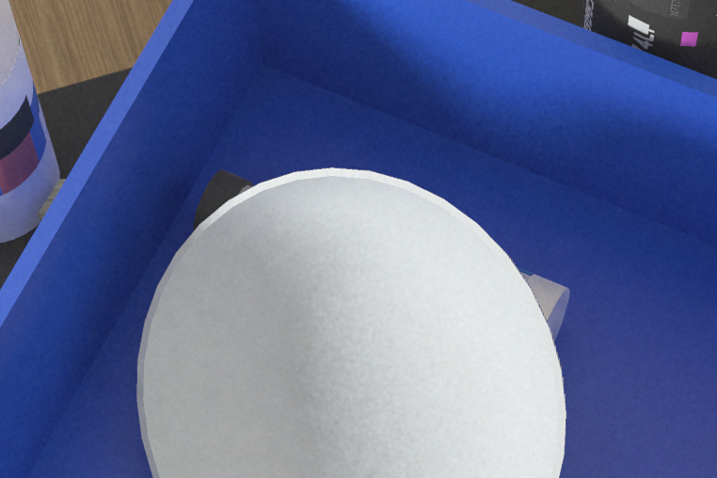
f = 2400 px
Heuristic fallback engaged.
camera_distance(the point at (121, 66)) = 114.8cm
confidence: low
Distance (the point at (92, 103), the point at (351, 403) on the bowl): 19.9cm
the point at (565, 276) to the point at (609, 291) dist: 2cm
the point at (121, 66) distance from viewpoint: 204.9cm
